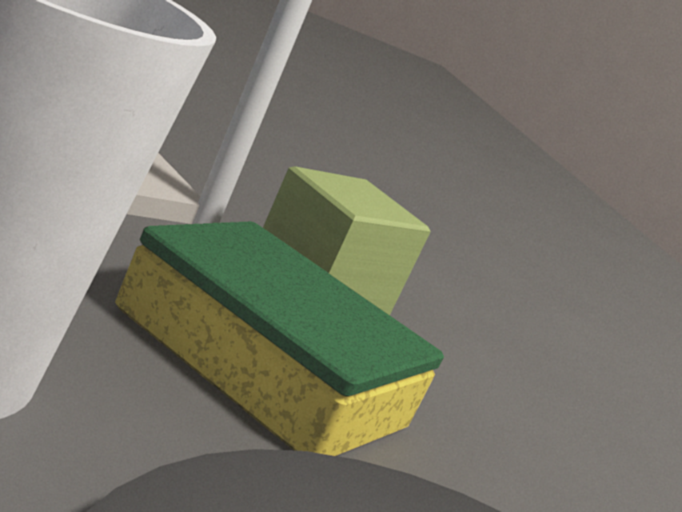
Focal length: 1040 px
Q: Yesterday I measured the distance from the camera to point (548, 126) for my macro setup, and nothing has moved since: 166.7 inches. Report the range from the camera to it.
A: 166.7 inches.
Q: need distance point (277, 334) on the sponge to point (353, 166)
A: 18.2 inches.
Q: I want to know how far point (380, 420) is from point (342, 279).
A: 4.6 inches.
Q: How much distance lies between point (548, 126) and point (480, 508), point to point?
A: 157.1 inches.
